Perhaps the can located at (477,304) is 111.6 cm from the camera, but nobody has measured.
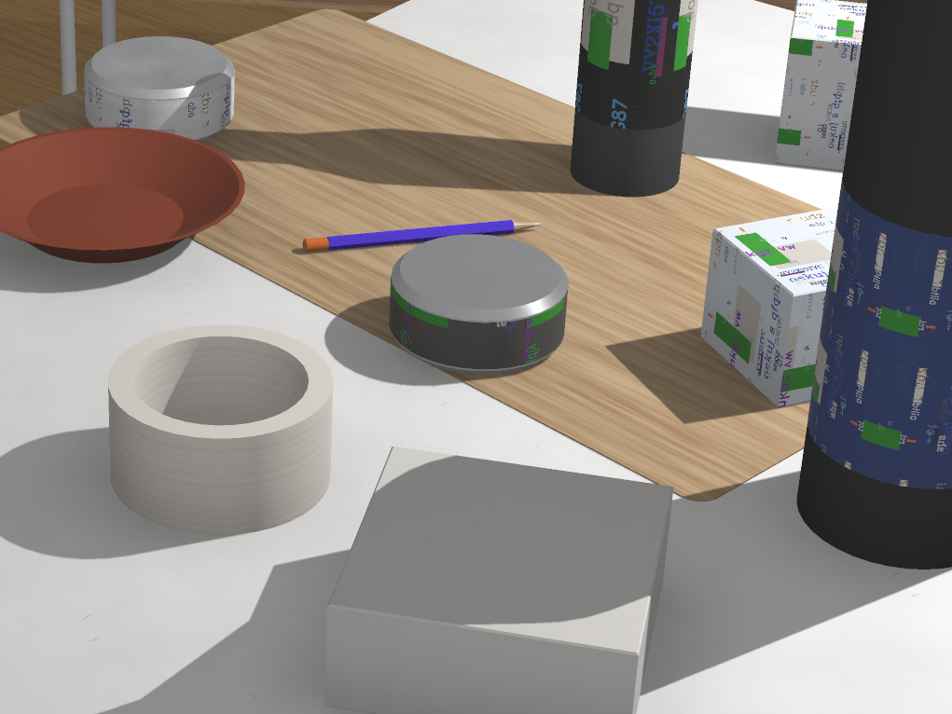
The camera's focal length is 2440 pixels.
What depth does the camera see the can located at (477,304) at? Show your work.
True size ≈ 8.3 cm
Edge pixels: (389, 299), (565, 308)
Size in the image = √((565 - 389)² + (308 - 299)²) = 176 px
Depth = focal length · true size / size in the image = 2440 · 8.3 / 176 = 115.1 cm
